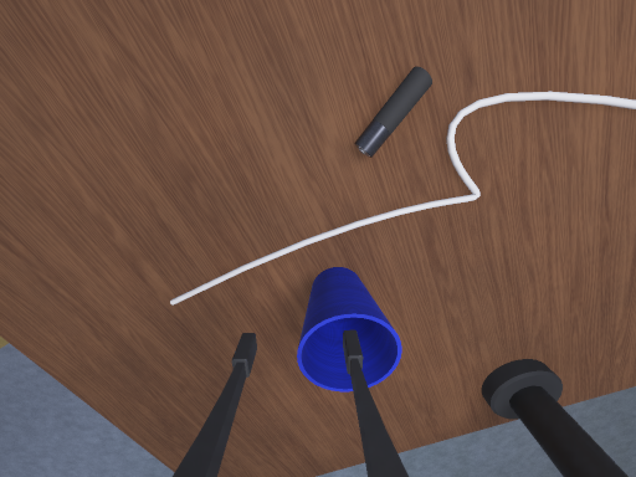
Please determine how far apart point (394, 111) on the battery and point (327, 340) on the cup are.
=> 199 millimetres
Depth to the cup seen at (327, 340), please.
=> 212 millimetres
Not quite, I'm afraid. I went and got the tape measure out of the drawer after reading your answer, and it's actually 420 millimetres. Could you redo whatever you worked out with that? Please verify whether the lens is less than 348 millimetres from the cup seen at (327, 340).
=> No
